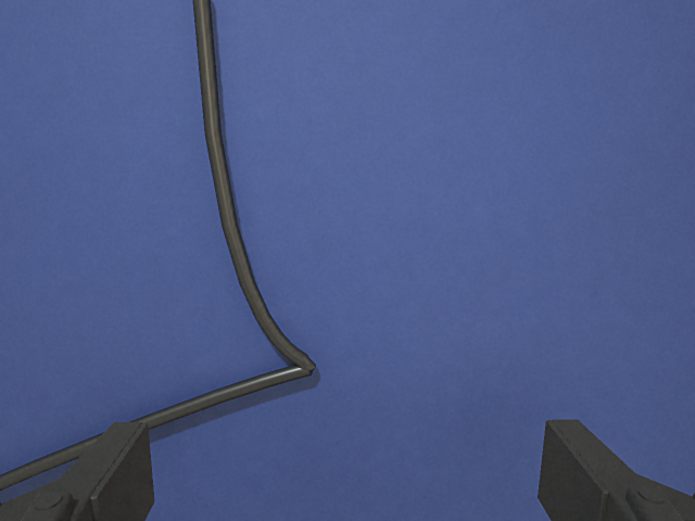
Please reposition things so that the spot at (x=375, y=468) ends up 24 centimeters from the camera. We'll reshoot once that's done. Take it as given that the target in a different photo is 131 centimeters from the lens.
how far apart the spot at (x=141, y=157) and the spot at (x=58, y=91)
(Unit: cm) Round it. 3
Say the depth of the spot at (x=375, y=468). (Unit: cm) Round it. 19
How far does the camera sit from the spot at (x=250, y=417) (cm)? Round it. 18
